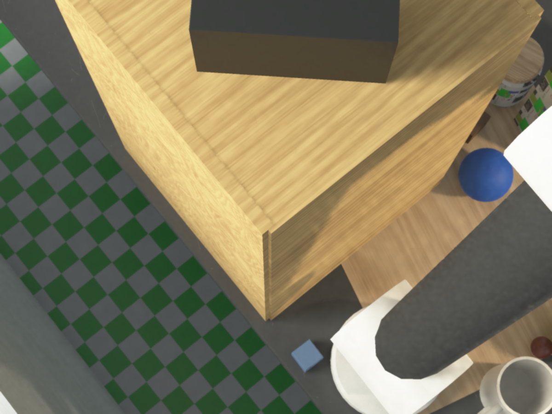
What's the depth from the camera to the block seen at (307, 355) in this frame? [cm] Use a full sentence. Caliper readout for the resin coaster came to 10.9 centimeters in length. Seen from the camera, the block seen at (307, 355) lies at a depth of 131 centimeters.
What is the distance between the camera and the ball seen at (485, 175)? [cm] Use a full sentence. The depth of the ball seen at (485, 175) is 132 centimeters.
